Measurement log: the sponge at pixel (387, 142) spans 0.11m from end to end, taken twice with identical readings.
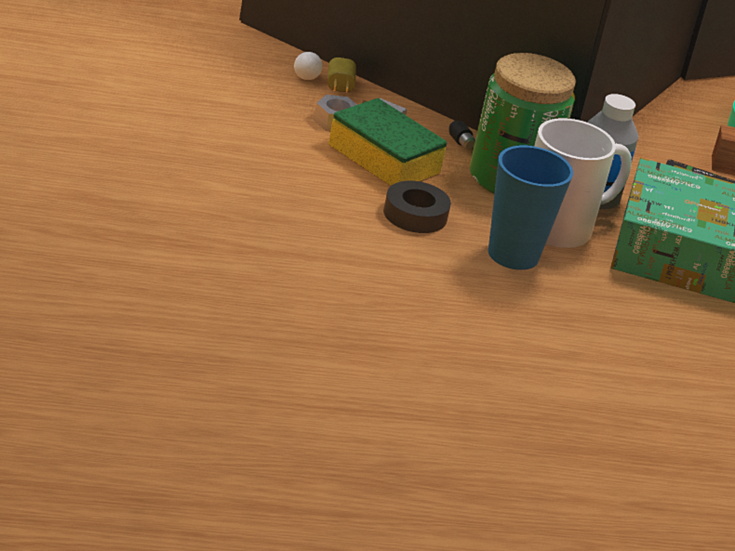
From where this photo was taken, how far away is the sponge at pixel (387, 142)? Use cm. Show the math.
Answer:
Real span = 11.0 cm (as stated)
Opposite edges: (337, 111), (435, 173)
Span in pixels = sqrt((435 - 337)^2 + (173 - 111)^2) = 116 px
Focal length: about 1780 px
Depth = focal length * real span / span in pixels = 1780 * 11.0 / 116 = 168.8 cm
